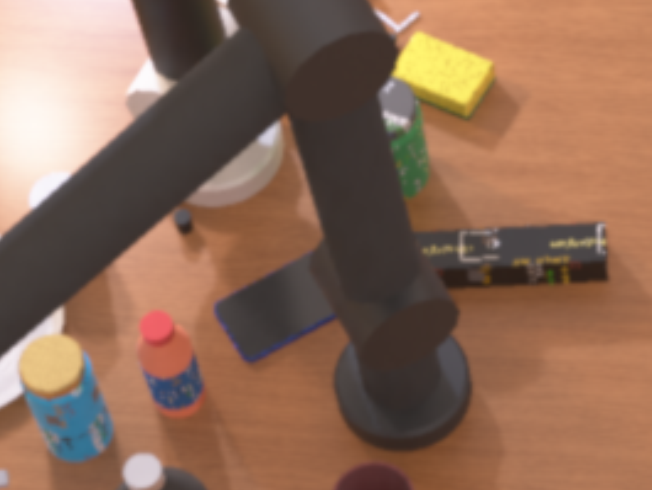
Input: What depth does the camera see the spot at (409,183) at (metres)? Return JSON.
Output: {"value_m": 2.7}
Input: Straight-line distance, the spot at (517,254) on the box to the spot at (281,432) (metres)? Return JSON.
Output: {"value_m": 0.27}
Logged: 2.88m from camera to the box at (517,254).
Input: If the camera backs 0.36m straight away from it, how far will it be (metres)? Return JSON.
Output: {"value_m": 3.24}
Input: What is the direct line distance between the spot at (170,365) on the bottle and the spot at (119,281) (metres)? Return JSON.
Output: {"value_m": 0.2}
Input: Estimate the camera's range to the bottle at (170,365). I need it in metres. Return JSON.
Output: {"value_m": 2.79}
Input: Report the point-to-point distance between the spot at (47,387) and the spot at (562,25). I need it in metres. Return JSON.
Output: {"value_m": 0.72}
